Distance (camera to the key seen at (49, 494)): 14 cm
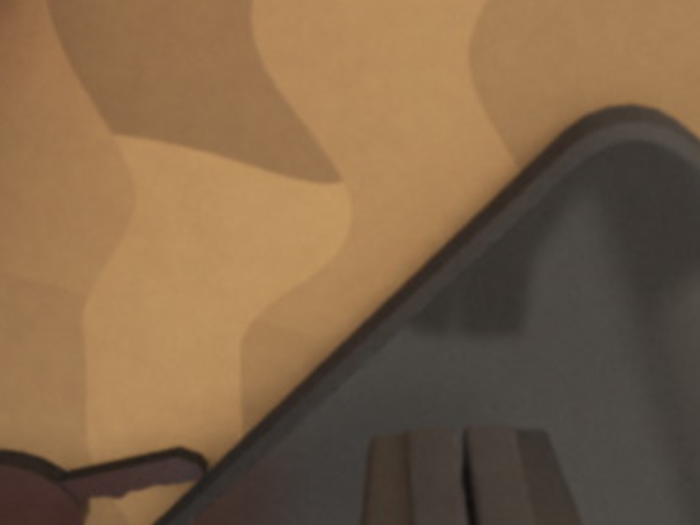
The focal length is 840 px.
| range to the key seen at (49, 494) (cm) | 14 |
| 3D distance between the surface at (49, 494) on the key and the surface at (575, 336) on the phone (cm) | 9 |
